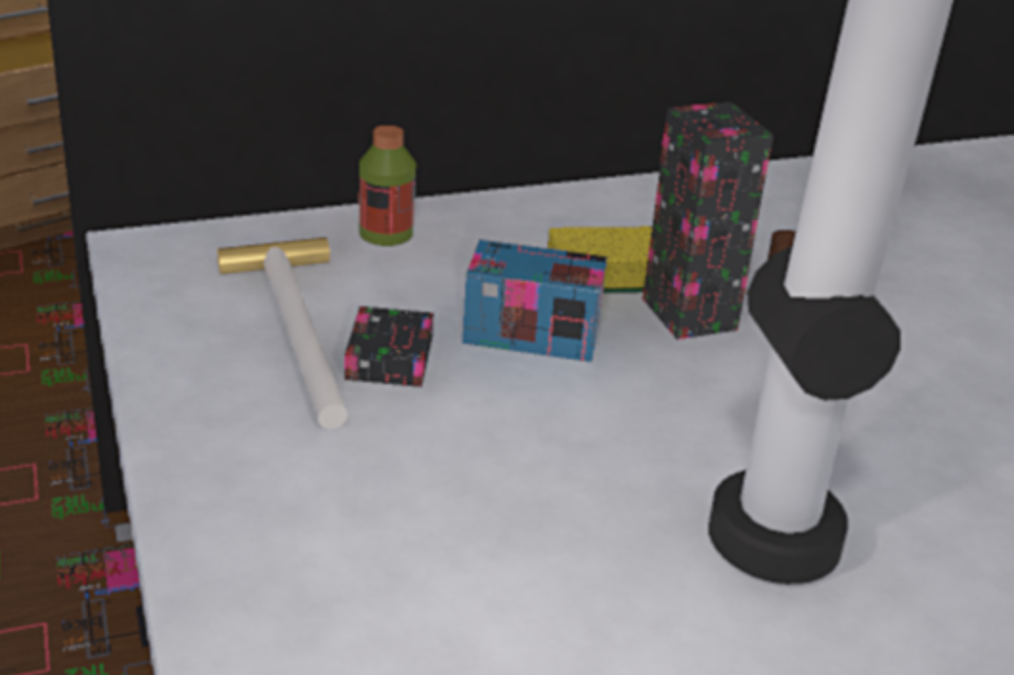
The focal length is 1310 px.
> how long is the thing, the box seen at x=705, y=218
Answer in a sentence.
That's around 22 cm.
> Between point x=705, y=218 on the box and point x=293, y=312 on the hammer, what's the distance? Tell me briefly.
Around 38 cm, point to point.
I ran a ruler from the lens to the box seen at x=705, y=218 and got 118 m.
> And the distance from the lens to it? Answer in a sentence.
I think there's been a mix-up: it looks like 118 cm, not 118 m.
